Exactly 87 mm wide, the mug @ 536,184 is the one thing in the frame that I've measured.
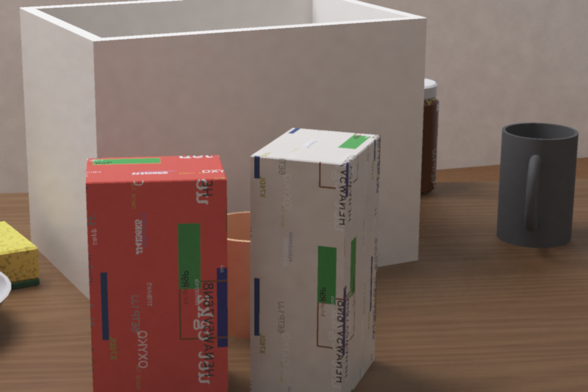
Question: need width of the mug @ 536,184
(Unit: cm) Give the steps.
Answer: Actual size = 8.7 cm, as given
Answer: 8.7 cm
